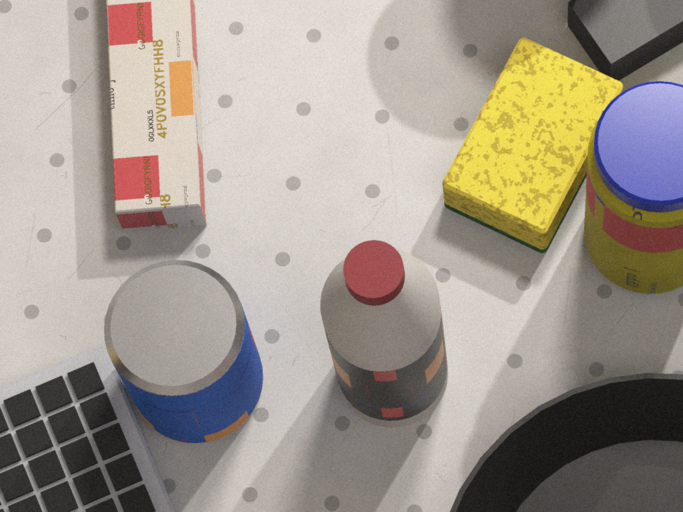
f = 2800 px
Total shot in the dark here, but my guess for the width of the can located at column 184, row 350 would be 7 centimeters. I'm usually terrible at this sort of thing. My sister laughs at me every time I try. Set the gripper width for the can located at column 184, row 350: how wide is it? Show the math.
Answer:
Depth ≈ 145.8 cm
Edge pixels: (123, 382), (246, 321)
Apparent size = √((246 - 123)² + (382 - 321)²) = 137 px
Actual size = depth · apparent size / focal length = 145.8 · 137 / 2800 = 7.1 cm
